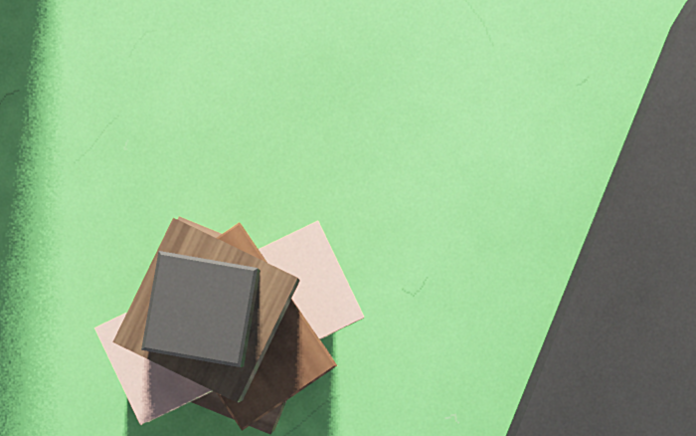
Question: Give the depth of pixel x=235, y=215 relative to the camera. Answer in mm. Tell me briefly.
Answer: About 806 millimetres from the camera.

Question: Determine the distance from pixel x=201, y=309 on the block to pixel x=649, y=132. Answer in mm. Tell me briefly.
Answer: Straight line: 180 millimetres.

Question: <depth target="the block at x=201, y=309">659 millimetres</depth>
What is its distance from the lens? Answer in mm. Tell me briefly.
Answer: Using the given value, 659 millimetres.

